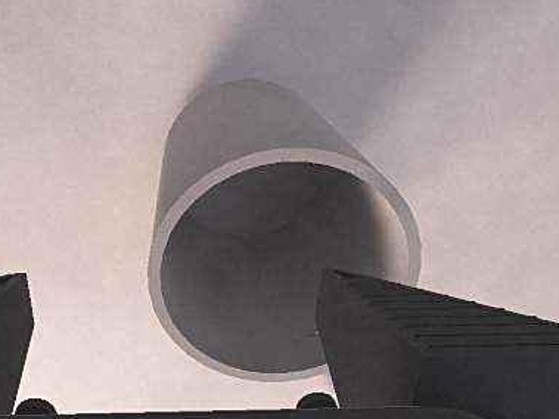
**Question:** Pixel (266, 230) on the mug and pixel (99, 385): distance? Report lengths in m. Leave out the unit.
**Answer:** 0.12

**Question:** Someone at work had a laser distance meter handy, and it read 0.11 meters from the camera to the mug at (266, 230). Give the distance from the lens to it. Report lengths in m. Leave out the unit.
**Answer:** 0.11

